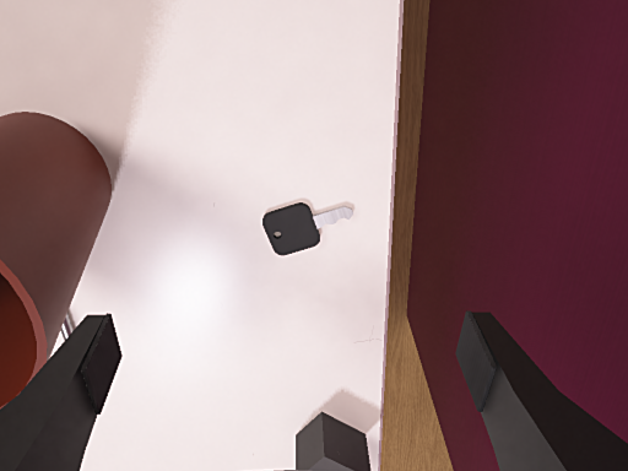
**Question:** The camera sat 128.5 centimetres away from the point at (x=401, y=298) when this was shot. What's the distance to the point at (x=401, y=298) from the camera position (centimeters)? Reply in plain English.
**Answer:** From what you told me, 128.5 centimeters.

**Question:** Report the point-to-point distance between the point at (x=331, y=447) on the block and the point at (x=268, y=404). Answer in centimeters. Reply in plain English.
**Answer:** It comes to 4.2 centimeters.

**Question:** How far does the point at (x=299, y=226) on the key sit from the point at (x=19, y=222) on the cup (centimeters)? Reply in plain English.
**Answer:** I get 11.4 centimeters.

